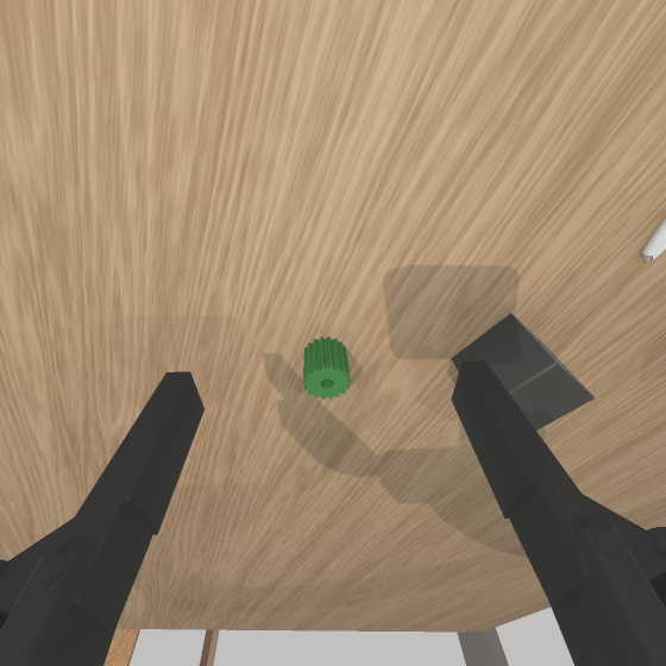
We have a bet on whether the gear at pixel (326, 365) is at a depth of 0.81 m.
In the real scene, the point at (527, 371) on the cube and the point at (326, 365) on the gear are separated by 0.089 m, point to point.
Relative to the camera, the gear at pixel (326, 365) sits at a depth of 0.146 m.
